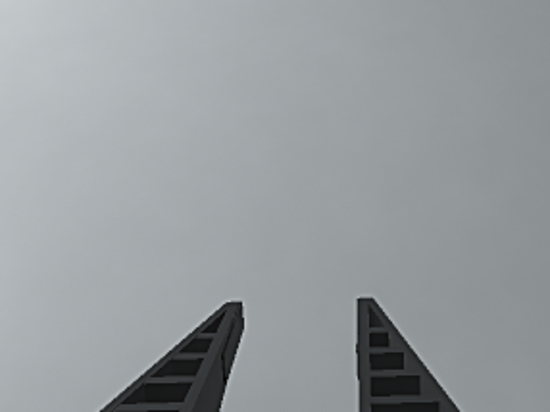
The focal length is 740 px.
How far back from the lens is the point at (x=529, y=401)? about 295 mm
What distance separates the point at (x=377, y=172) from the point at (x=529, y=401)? about 135 mm
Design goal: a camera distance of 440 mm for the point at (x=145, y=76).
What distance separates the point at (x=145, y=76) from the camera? about 436 mm
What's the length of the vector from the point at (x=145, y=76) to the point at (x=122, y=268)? about 133 mm
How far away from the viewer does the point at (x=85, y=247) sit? about 364 mm
